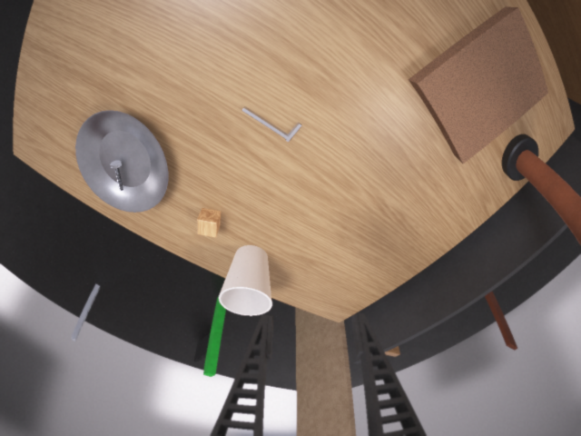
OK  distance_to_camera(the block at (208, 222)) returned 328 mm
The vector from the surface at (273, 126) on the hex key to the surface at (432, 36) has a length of 206 mm.
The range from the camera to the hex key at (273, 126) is 270 mm.
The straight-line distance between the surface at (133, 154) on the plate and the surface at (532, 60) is 518 mm.
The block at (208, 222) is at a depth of 328 mm.
